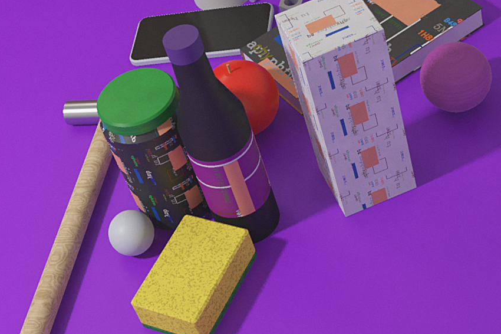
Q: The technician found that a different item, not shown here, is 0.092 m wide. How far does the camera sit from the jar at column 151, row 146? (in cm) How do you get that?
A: Actual size ~ 6.3 cm
Opposite edges: (115, 159), (182, 142)
Apparent size = sqrt((182 - 115)**2 + (159 - 142)**2) = 69 px
Focal length ~ 1120 px
Distance from the camera = focal length * actual size / apparent size = 1120 * 6.3 / 69 = 102.3 cm
